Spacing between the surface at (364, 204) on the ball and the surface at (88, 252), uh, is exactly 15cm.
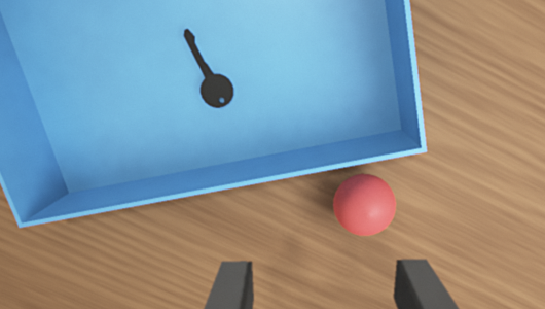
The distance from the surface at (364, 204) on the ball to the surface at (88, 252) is 15cm.
